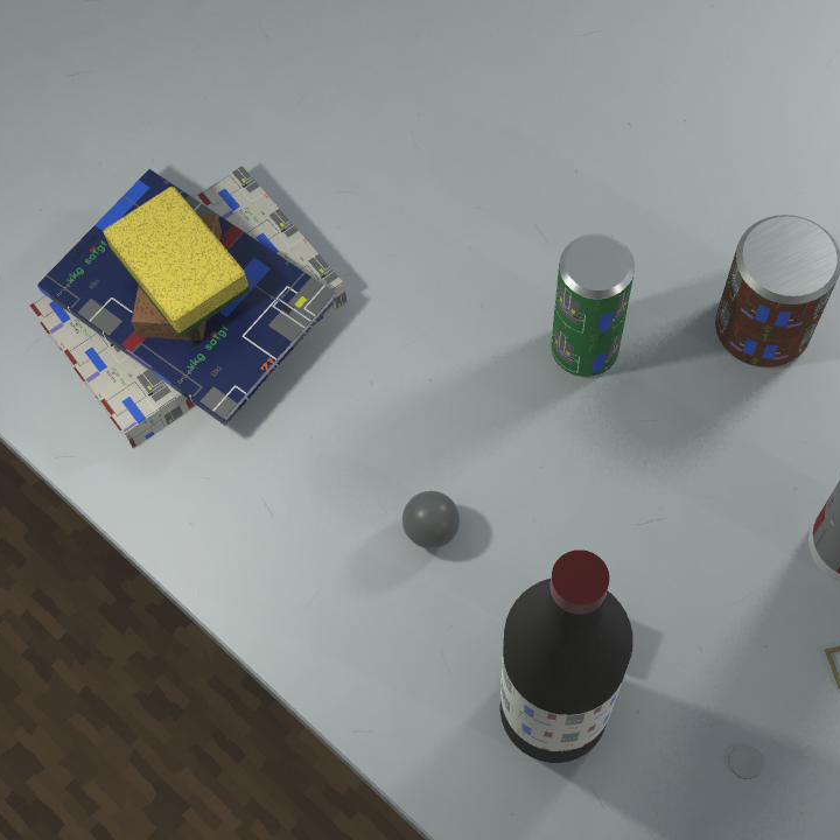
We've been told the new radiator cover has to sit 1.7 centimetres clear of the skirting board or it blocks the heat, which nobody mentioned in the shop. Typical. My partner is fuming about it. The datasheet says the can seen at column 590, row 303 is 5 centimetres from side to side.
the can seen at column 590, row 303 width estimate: 5 centimetres
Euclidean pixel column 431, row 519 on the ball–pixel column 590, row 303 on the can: 19 centimetres
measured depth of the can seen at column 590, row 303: 101 centimetres
